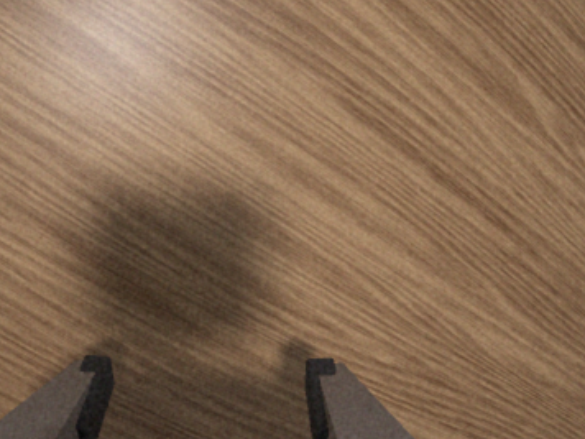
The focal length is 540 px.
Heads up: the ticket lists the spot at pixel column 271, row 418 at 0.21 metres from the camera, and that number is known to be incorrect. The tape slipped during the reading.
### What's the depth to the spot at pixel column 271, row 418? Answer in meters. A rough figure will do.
Roughly 0.17 metres.

